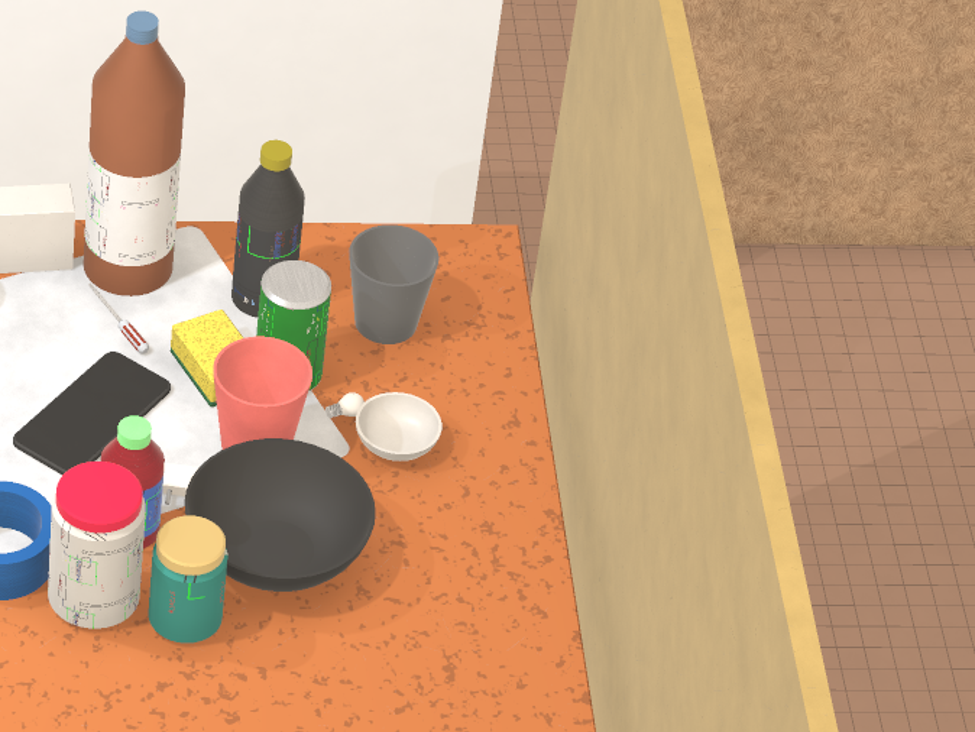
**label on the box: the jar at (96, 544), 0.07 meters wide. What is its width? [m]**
0.07 meters

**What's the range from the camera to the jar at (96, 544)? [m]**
2.97 meters

